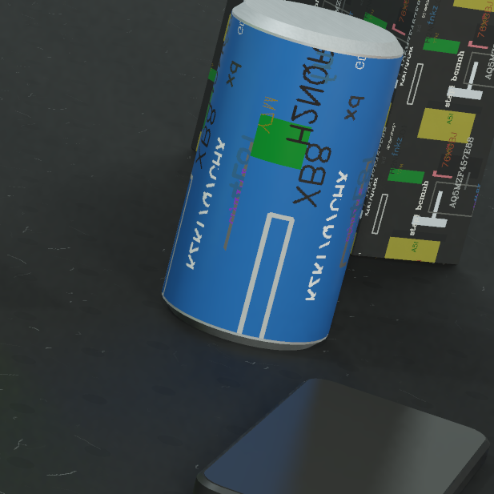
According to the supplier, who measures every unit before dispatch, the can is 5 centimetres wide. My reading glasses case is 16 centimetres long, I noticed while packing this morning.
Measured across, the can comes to 5 centimetres.
